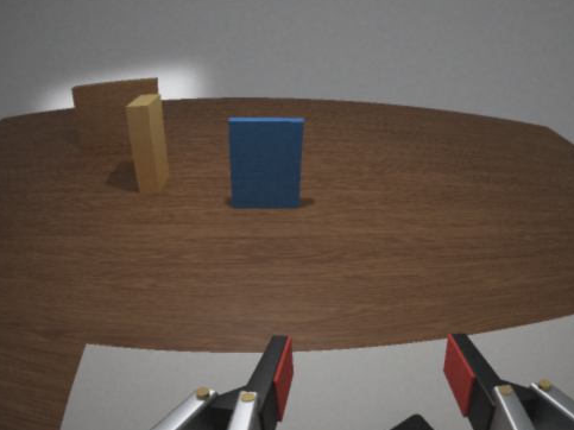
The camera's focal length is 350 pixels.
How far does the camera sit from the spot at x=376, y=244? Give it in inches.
~77.3 inches

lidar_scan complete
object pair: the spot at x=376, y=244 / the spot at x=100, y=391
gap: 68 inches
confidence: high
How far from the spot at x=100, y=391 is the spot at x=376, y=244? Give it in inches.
68 inches

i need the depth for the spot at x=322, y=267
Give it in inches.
~71.1 inches

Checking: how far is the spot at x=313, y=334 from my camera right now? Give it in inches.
~57.1 inches

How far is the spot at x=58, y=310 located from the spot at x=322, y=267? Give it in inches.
~54.9 inches

